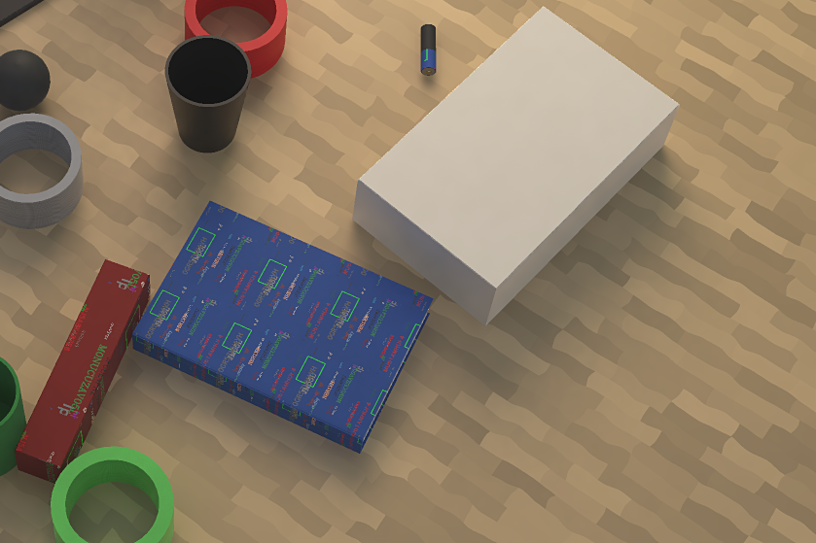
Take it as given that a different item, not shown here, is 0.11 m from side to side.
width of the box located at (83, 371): 0.05 m
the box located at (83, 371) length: 0.2 m
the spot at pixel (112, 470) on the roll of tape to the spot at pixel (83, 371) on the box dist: 0.09 m
